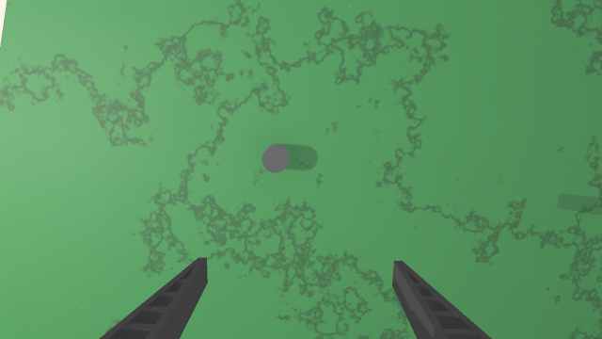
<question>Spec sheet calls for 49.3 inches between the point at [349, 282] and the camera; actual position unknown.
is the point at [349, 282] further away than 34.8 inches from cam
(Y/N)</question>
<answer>N</answer>
